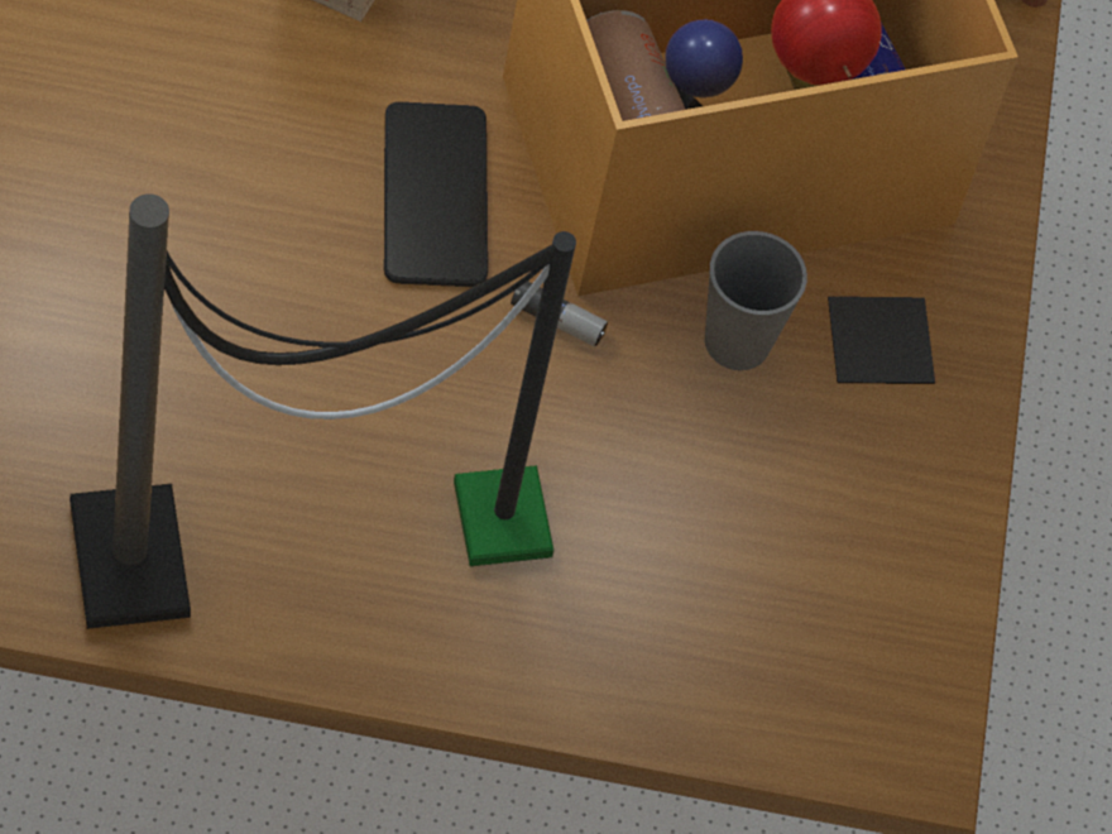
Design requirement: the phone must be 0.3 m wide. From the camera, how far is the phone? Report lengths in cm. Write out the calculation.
Real span ≈ 7.6 cm
Edge pixels: (384, 193), (487, 193)
Apparent span = 487 - 384 = 103 px
Focal length ≈ 3950 px
Distance = focal length * real span / apparent span = 3950 * 7.6 / 103 = 291.5 cm
